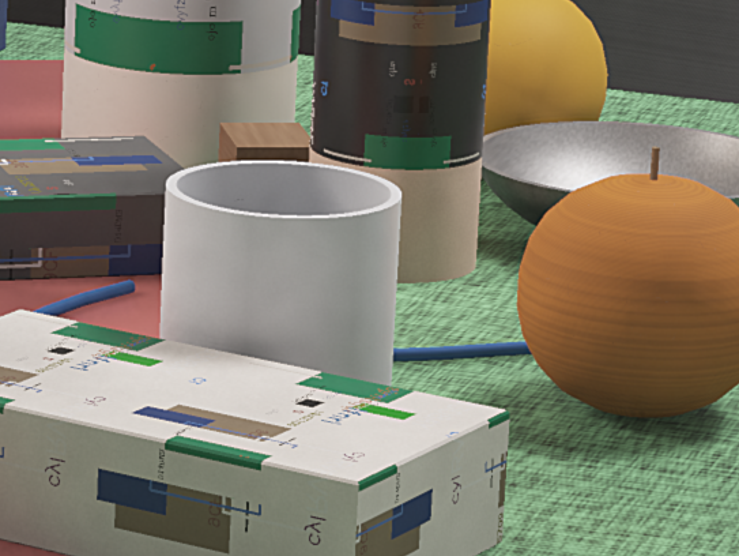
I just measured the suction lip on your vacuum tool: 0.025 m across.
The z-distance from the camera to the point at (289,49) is 1.78 m.
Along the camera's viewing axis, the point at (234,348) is 1.41 m out.
